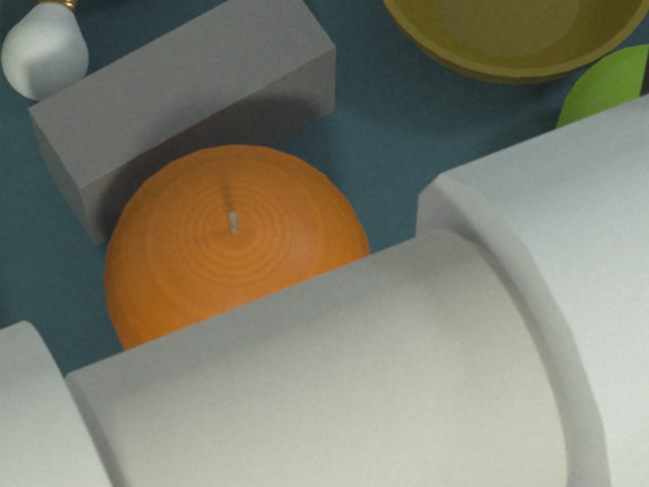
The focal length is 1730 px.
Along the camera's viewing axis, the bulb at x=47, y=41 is 57.4 cm out.
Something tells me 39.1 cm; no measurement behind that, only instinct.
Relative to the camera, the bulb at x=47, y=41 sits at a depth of 57.4 cm.
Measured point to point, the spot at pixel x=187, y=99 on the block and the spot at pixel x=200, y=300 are 8.2 cm apart.
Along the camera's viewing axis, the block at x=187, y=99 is 54.7 cm out.
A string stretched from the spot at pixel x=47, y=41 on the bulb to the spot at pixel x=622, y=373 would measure 36.3 cm.
